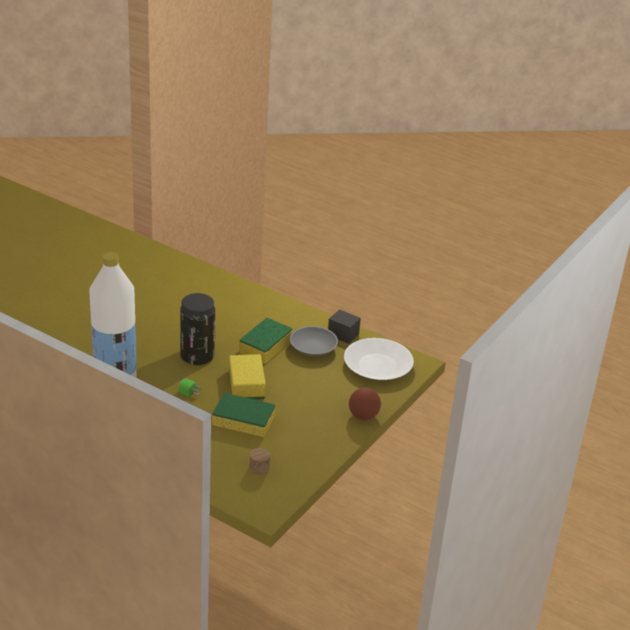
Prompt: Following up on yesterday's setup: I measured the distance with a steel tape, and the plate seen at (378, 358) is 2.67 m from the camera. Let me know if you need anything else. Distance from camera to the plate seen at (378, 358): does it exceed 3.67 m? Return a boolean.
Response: false

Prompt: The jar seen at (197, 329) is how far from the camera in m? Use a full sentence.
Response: The jar seen at (197, 329) is at a depth of 2.56 m.

